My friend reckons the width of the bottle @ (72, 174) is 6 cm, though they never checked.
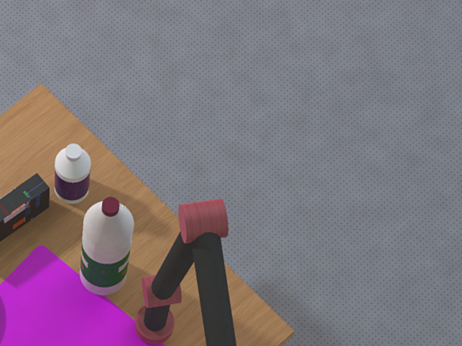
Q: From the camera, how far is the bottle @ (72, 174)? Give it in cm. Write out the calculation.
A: Real span ≈ 6.4 cm
Opposite edges: (54, 173), (89, 173)
Apparent span = 89 − 54 = 35 px
Focal length ≈ 1500 px
Depth = focal length × real span ÷ apparent span = 1500 × 6.4 ÷ 35 = 274.3 cm
